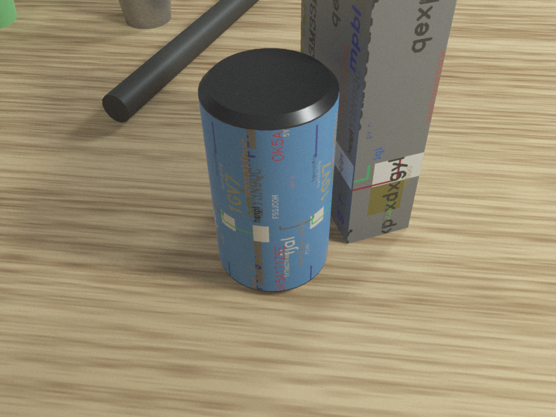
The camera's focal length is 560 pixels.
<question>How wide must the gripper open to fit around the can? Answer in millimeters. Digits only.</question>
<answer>62</answer>
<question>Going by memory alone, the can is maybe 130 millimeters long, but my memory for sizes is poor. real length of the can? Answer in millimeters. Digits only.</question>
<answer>132</answer>
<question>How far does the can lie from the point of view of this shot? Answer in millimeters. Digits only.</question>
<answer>252</answer>
